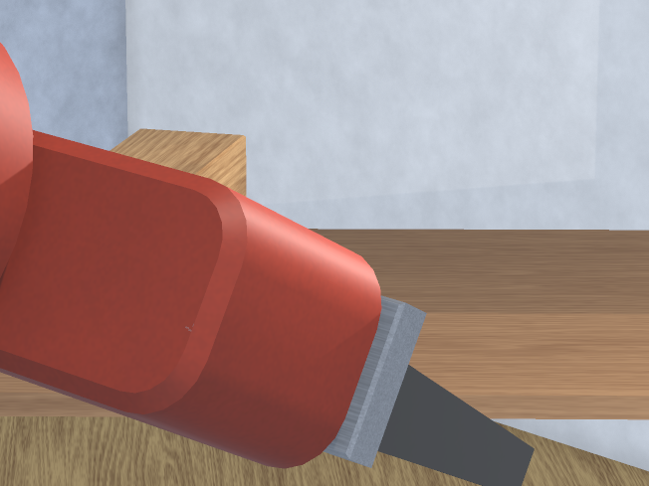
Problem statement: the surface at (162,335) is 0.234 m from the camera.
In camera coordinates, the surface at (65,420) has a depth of 2.828 m.
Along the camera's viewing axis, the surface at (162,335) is 0.234 m out.
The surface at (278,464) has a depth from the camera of 0.251 m.
